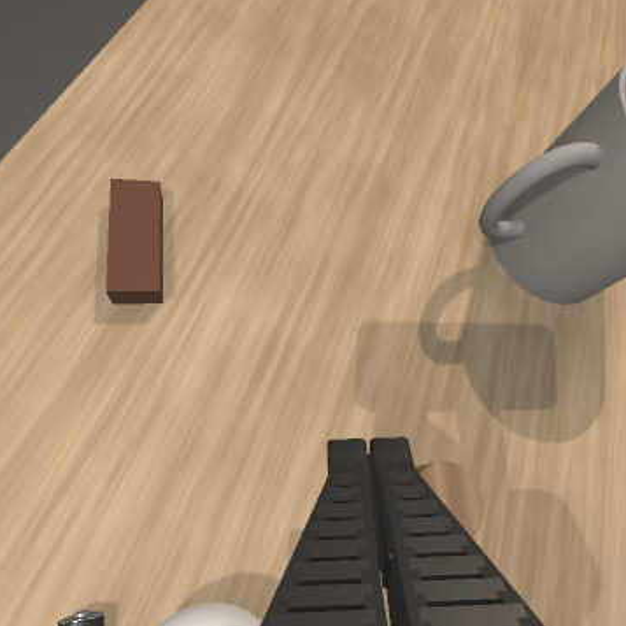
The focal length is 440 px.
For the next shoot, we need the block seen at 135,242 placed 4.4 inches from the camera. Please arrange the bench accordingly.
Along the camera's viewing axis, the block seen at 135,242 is 8.1 inches out.
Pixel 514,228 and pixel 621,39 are 11.9 inches apart.
